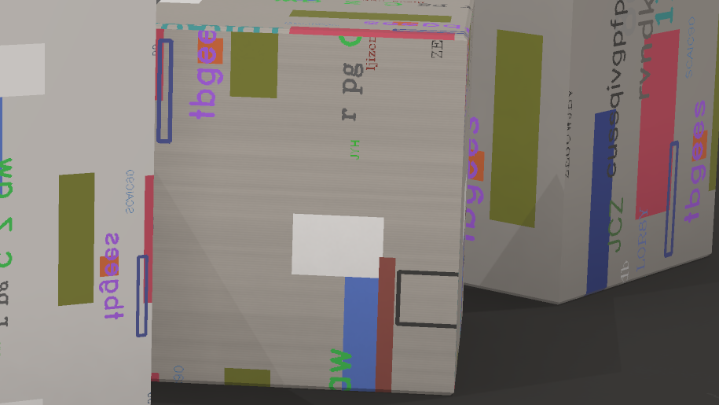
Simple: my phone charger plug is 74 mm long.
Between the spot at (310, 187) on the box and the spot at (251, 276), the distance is 22 mm.
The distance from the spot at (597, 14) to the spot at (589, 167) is 35 mm.
